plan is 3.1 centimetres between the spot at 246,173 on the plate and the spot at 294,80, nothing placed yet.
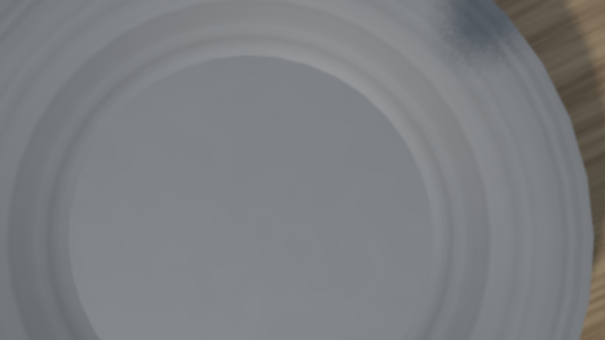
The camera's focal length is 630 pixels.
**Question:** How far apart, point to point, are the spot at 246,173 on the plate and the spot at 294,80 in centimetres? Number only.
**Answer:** 3.4

